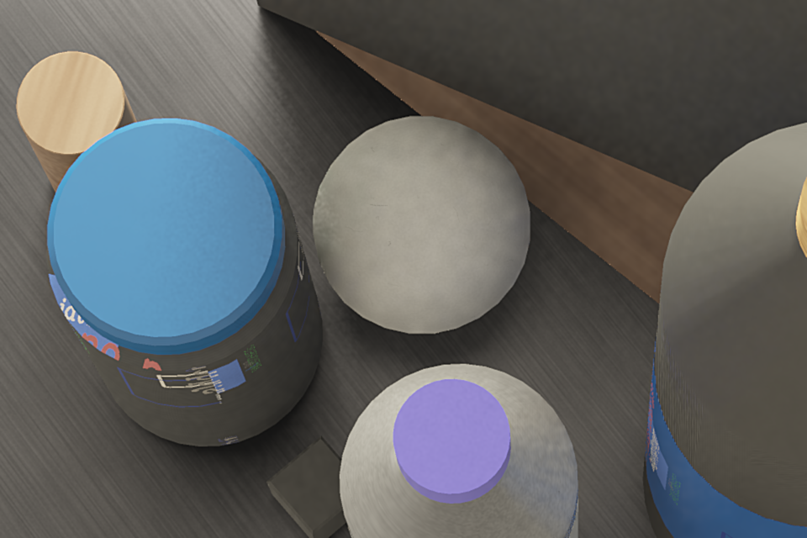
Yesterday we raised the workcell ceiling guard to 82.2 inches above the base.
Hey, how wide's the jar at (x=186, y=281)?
Roughly 2.8 inches
